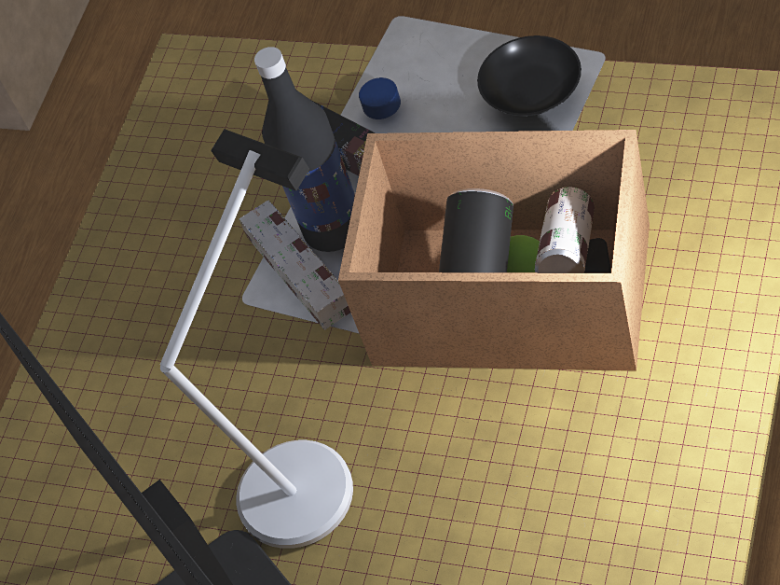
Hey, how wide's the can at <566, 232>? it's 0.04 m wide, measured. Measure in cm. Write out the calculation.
True size = 4.0 cm (your figure)
No estimate is needed, so the answer is 4.0 cm.
